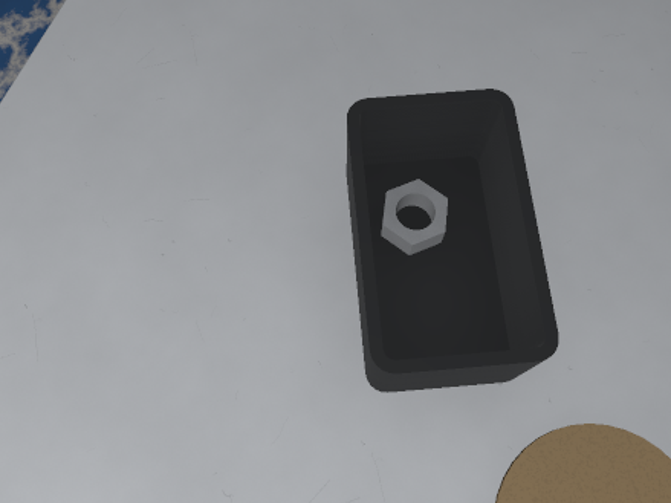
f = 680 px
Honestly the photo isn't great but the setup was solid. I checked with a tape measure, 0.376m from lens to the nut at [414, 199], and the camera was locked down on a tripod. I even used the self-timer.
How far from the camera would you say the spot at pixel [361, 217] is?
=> Seen from the camera, the spot at pixel [361, 217] lies at a depth of 0.314m.
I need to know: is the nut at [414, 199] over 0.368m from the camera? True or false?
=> true
